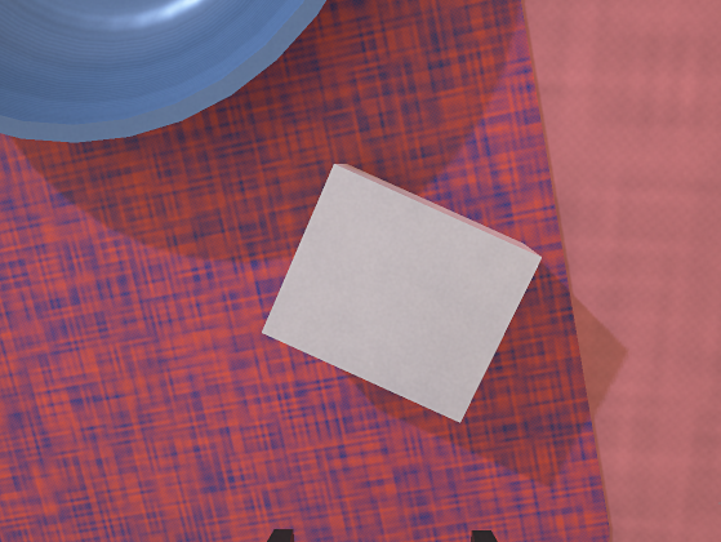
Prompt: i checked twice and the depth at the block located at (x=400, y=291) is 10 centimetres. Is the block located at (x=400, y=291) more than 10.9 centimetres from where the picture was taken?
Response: no

